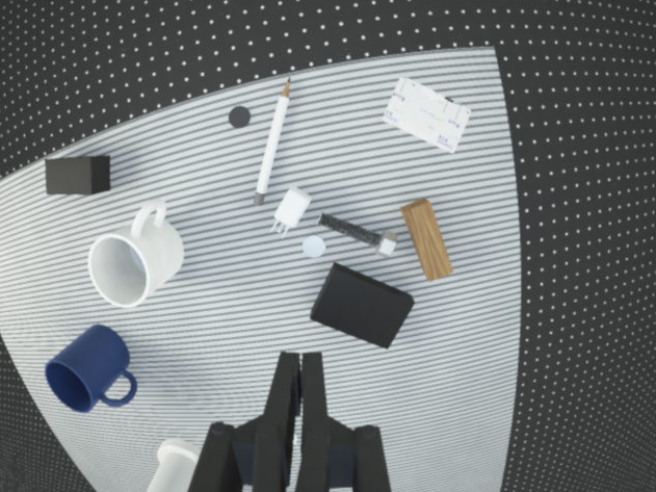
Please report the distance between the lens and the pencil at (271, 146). It's about 353 millimetres away.
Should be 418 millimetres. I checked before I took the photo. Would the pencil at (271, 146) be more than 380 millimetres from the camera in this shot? Yep
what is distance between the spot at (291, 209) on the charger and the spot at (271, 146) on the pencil It comes to 83 millimetres.
